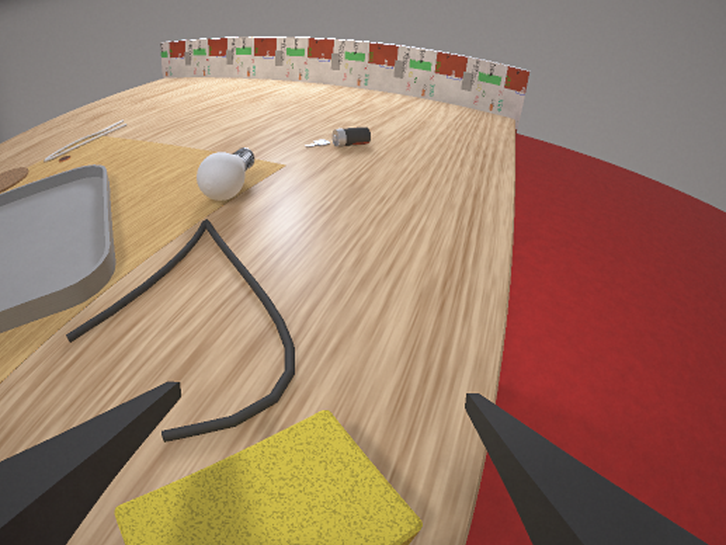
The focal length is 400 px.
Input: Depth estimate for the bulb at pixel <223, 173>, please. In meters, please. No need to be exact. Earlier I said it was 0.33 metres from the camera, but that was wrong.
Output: 0.37 metres
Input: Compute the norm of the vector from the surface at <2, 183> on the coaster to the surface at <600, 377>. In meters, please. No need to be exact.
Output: 1.86 metres
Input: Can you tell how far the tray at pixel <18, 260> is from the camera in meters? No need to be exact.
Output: 0.29 metres
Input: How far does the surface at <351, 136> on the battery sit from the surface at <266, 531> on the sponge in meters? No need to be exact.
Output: 0.51 metres
